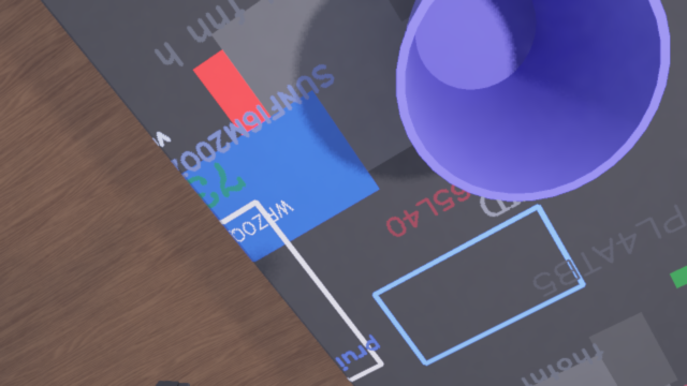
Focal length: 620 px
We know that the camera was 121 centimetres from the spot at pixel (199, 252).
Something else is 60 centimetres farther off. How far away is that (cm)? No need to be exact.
181 centimetres
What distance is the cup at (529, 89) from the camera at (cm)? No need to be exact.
around 28 centimetres
